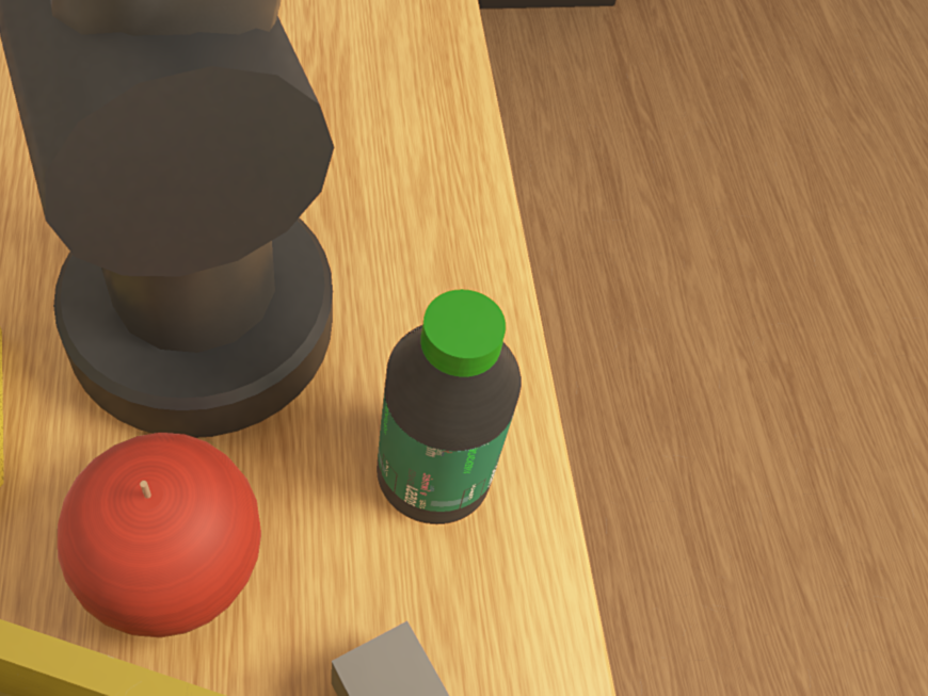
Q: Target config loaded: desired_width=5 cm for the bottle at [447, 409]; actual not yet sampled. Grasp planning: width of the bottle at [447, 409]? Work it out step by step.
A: Distance from the camera ≈ 39.2 cm
Endpoints: (384, 387), (509, 425)
Size in pixels = √((509 − 384)² + (425 − 387)²) = 131 px
Focal length ≈ 1020 px
Physical size = distance from the camera × size in pixels / focal length = 39.2 × 131 / 1020 = 5.0 cm
